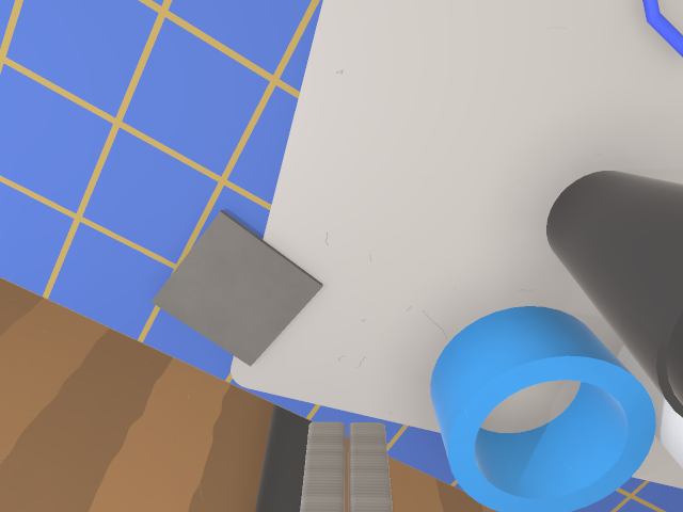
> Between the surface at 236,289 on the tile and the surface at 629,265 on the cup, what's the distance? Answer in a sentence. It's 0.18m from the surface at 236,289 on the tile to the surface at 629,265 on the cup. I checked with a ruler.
The Euclidean distance from the surface at 236,289 on the tile to the surface at 629,265 on the cup measures 0.18m.
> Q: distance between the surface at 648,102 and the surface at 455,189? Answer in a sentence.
The direct distance between the surface at 648,102 and the surface at 455,189 works out to 0.1m.
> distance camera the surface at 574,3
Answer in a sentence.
The surface at 574,3 sits 0.21m from the camera.
